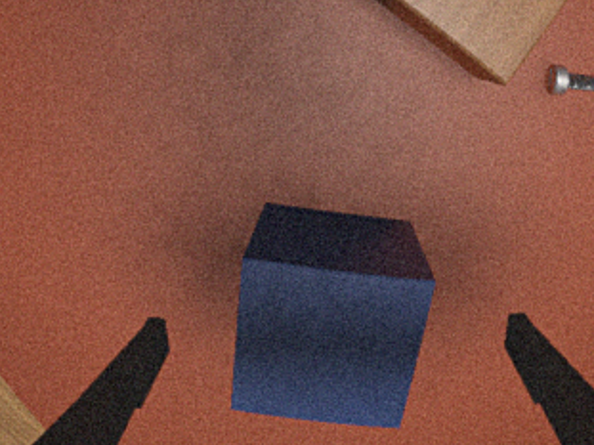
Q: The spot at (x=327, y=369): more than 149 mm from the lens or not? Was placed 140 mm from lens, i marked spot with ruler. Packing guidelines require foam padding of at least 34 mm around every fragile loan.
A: No.
